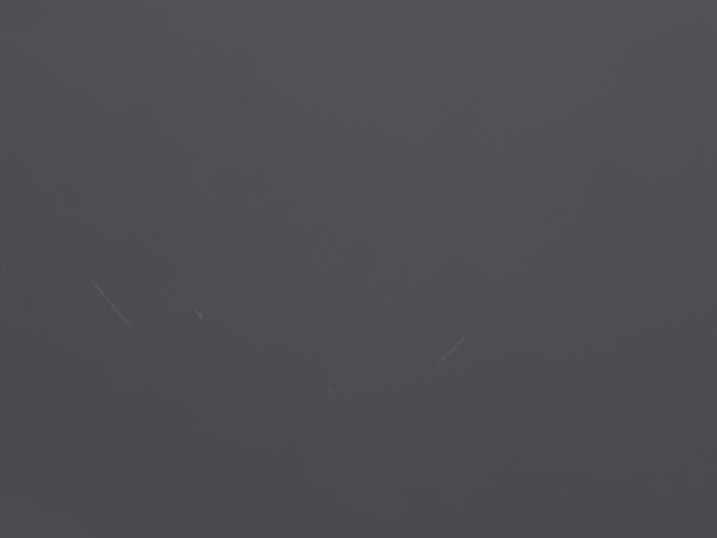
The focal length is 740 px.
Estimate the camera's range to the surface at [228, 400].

192 mm

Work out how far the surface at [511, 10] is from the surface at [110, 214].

102 mm

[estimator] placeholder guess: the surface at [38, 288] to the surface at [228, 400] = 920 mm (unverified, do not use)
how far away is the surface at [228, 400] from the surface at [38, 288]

60 mm

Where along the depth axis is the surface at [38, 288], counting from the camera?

186 mm

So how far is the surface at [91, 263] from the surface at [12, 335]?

42 mm

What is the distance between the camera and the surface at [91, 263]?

178 mm

